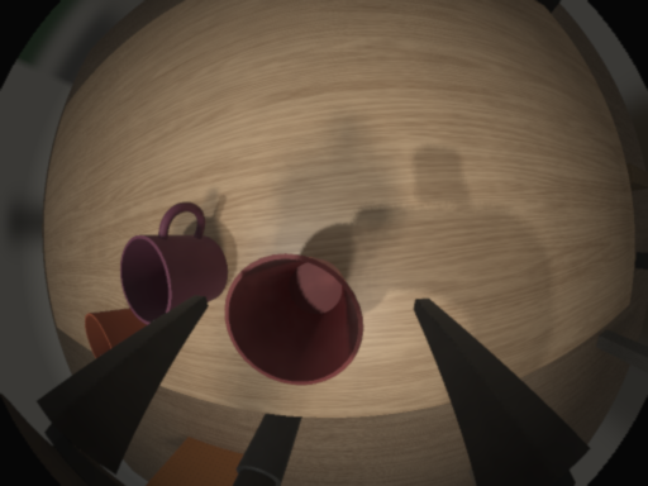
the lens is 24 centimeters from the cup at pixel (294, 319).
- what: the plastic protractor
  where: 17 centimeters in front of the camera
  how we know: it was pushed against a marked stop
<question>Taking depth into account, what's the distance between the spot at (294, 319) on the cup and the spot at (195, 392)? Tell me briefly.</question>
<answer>29.3 centimeters</answer>
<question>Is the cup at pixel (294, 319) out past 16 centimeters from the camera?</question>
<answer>yep</answer>
